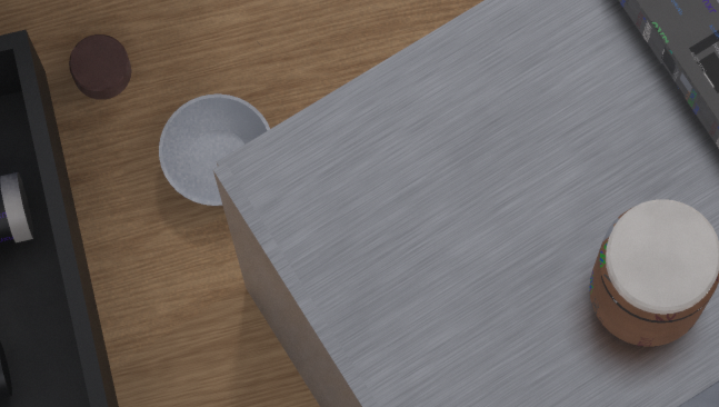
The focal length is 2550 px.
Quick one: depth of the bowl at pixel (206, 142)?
Roughly 220 cm.
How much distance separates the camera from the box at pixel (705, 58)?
Its depth is about 175 cm.
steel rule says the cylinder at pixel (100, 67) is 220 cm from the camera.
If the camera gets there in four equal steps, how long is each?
That comes to 55 cm.
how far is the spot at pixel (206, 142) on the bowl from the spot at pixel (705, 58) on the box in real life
It comes to 59 cm.
